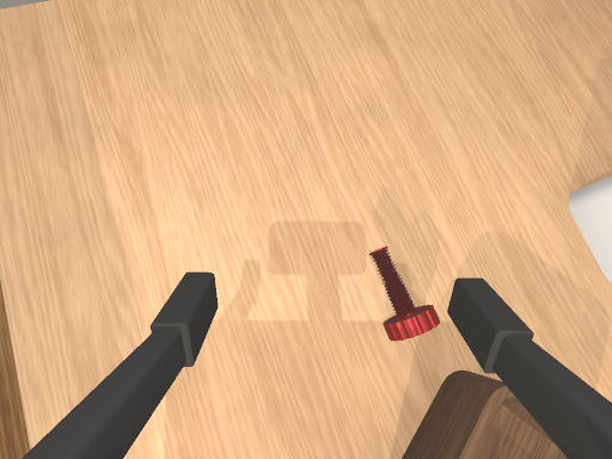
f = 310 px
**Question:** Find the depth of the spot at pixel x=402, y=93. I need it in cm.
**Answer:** 30.1

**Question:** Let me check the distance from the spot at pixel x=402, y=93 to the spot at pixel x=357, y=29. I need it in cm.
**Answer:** 8.4

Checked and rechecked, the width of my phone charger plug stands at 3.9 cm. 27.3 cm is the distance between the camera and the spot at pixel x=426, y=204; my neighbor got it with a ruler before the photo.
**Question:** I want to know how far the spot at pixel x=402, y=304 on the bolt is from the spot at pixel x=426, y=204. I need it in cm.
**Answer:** 9.7

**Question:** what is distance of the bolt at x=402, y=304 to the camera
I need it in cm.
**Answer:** 22.4

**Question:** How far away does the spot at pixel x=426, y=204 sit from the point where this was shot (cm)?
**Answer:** 27.3

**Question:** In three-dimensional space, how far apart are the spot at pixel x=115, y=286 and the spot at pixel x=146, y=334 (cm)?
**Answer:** 4.3

